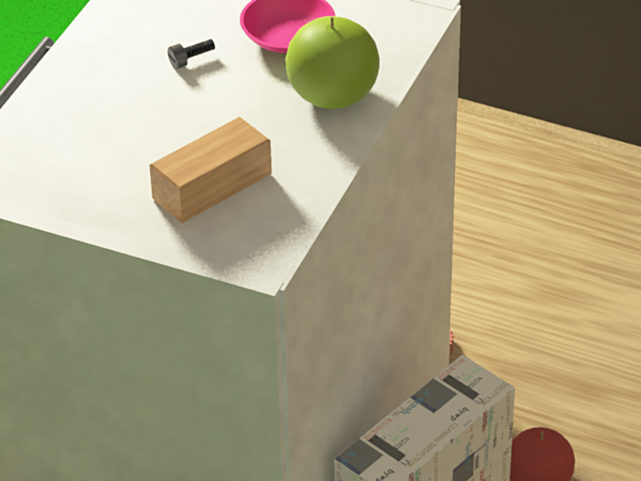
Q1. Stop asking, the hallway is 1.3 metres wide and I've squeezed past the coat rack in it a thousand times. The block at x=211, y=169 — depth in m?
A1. Approx. 1.64 metres

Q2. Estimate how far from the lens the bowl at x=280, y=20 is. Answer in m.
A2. Approx. 1.82 metres

